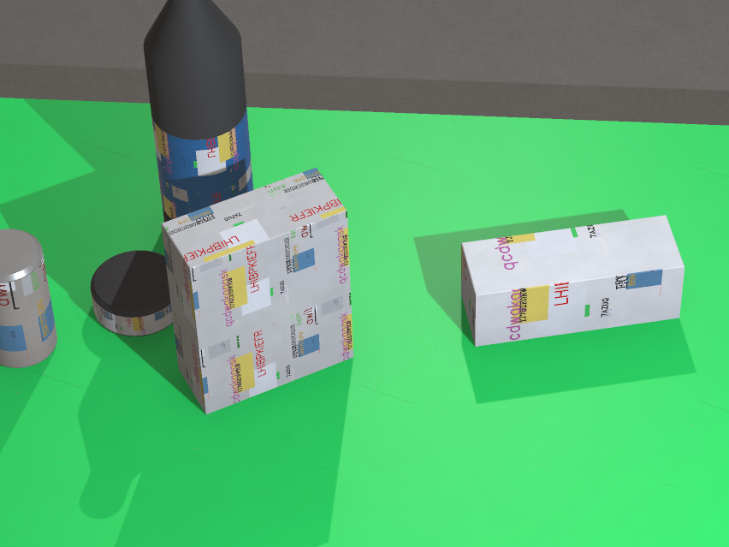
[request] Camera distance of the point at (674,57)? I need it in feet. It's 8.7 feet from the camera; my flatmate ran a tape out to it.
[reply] The camera is 8.7 feet from the point at (674,57).
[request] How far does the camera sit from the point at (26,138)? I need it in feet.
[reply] 6.2 feet.
